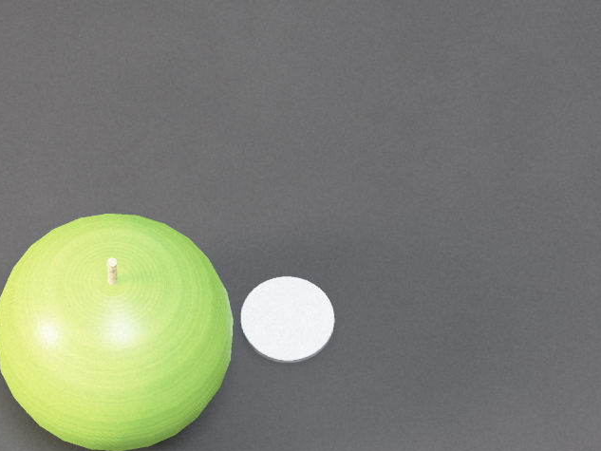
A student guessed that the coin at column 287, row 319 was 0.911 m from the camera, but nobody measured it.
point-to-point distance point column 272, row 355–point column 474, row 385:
0.055 m.
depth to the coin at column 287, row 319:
1.008 m.
